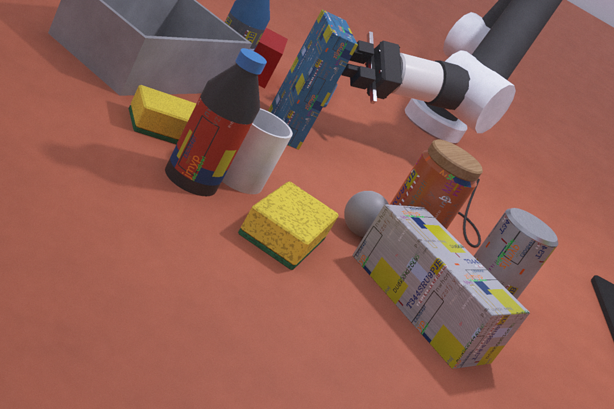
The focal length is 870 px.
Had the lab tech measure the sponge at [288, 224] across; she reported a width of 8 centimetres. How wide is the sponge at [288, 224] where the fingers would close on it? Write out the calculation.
True size: about 8.0 cm, as given
Answer: 8.0 cm
